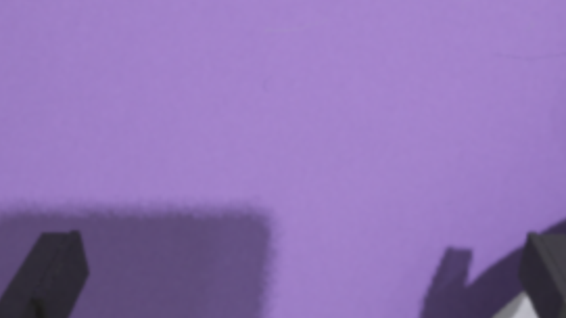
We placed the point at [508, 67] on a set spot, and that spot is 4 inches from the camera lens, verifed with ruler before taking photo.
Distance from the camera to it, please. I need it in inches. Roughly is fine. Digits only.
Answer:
4
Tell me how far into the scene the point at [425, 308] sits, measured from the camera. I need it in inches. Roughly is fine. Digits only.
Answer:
5
